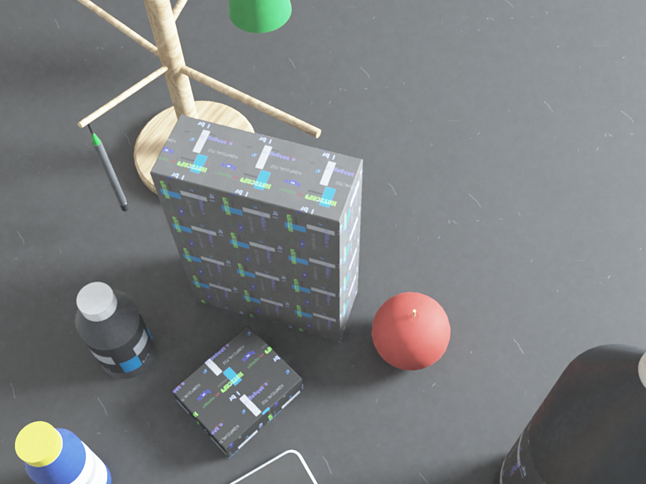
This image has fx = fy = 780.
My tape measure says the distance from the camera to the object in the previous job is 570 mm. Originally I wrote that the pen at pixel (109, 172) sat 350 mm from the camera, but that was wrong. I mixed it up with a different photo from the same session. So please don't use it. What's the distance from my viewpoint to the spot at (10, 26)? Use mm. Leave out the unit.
969
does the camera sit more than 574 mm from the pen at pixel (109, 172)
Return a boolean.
true
